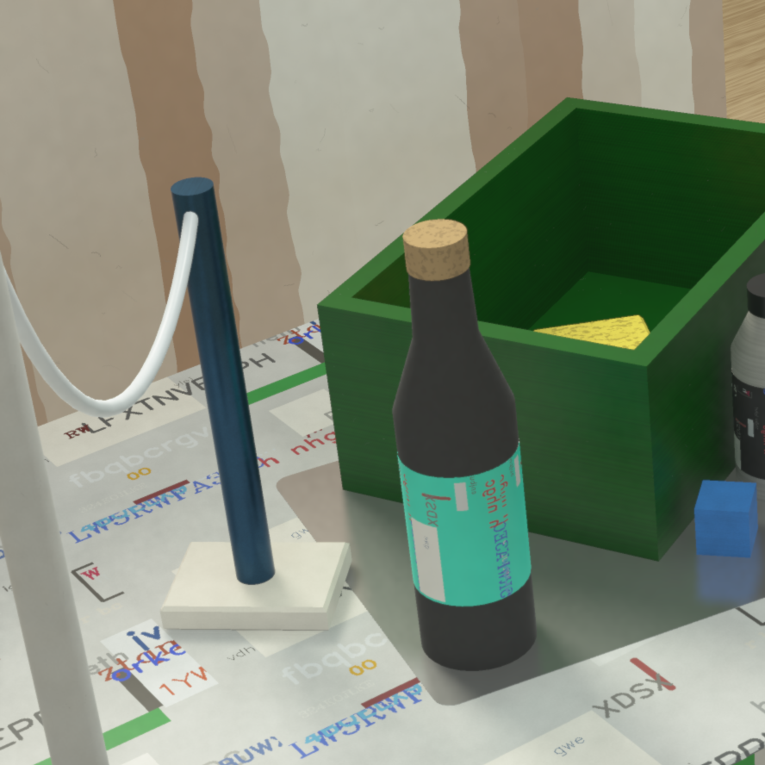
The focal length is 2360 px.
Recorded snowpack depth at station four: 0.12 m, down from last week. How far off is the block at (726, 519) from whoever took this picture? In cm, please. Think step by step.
True size ≈ 3.4 cm
Endpoints: (695, 517), (757, 520)
Size in the image = √((757 − 695)² + (520 − 517)²) = 62 px
Distance from the camera = focal length × true size / size in the image = 2360 × 3.4 / 62 = 129.4 cm
